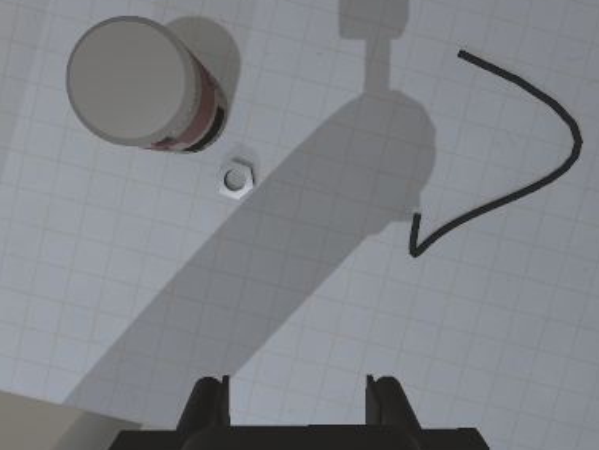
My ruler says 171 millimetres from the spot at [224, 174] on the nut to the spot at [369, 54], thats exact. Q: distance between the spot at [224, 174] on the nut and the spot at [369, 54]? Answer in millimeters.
171
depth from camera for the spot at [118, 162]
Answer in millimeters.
436
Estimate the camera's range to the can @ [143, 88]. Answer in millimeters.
284
